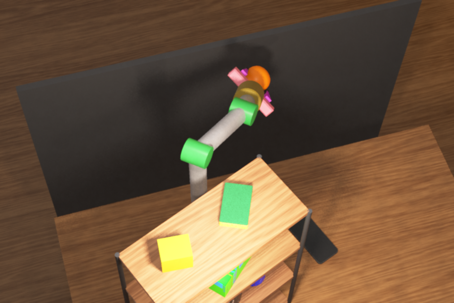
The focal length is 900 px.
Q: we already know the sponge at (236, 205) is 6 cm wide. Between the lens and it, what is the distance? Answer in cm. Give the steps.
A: Physical span ~ 6.0 cm (given)
Opposite edges: (222, 203), (249, 207)
Span in pixels = sqrt((249 - 222)**2 + (207 - 203)**2) = 27 px
Depth = focal length * physical span / span in pixels = 900 * 6.0 / 27 = 200.0 cm
